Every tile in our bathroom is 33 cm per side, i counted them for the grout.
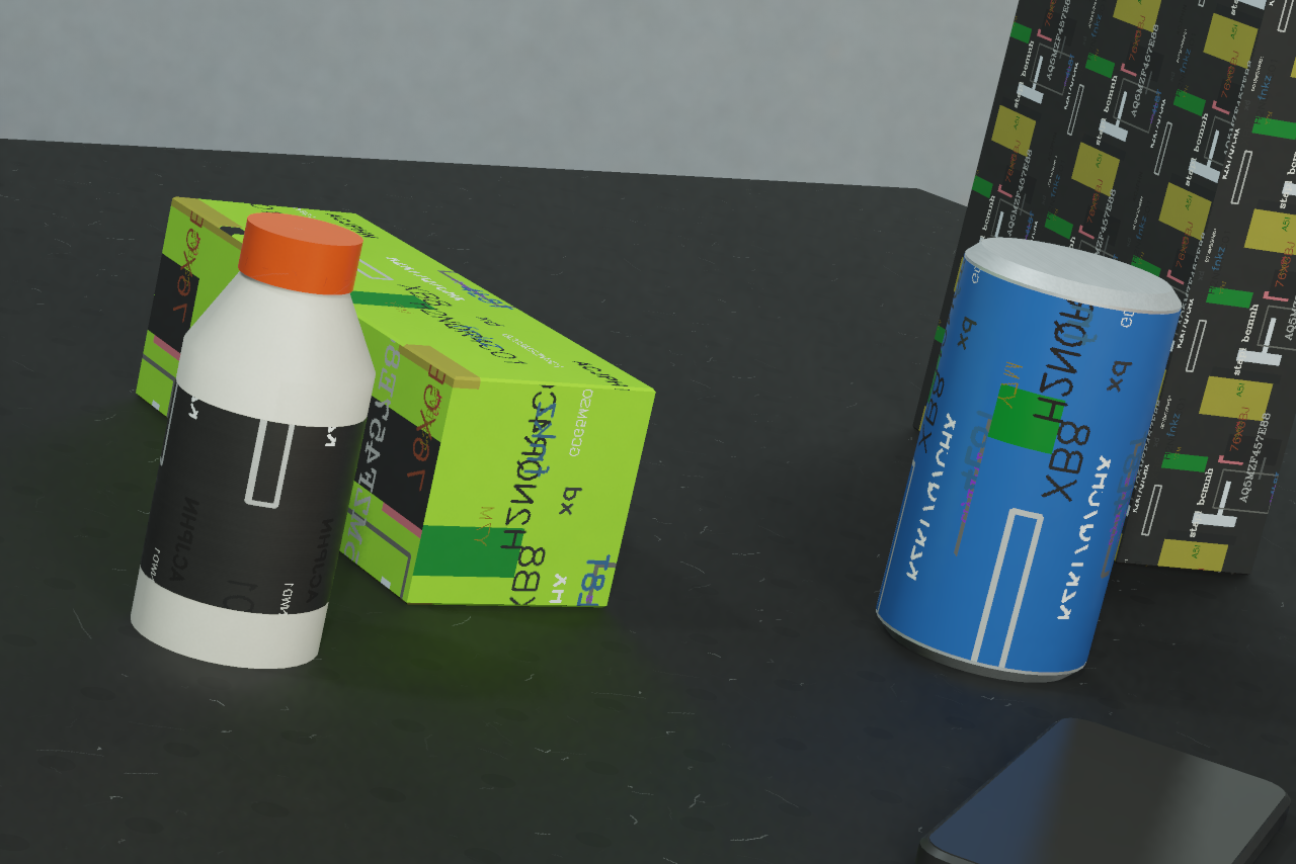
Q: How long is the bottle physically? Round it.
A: 12 cm
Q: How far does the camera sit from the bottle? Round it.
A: 82 cm
